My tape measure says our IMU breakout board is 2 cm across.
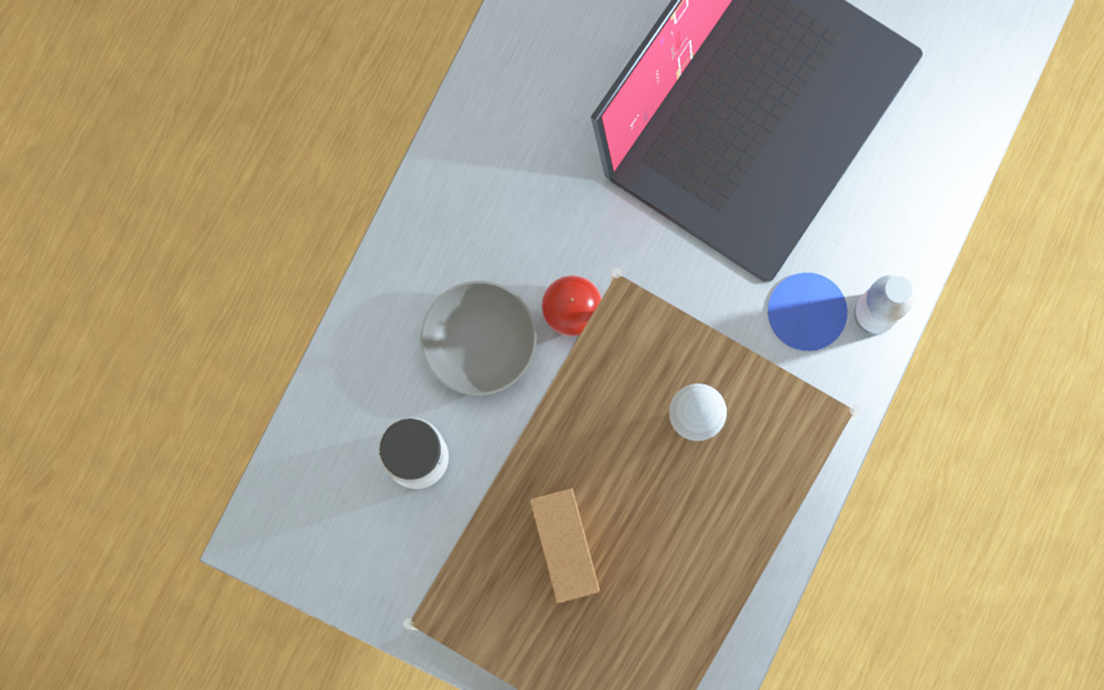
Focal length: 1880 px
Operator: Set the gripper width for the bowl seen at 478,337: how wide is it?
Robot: Approx. 13 cm.
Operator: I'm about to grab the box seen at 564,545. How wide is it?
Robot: Approx. 4 cm.
